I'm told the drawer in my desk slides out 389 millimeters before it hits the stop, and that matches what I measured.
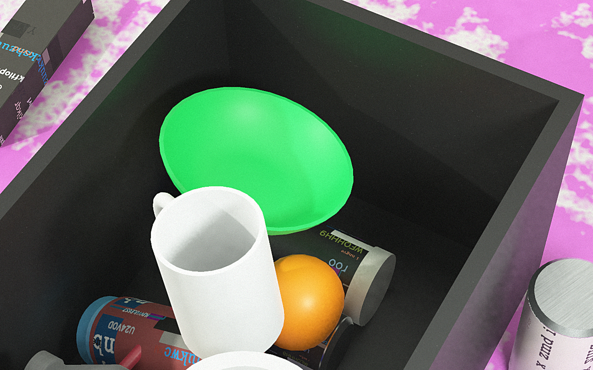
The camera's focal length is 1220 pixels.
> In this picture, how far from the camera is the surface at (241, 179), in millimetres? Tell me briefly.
896 millimeters or so.
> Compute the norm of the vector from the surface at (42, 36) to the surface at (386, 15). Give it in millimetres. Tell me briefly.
Estimated: 330 millimeters.
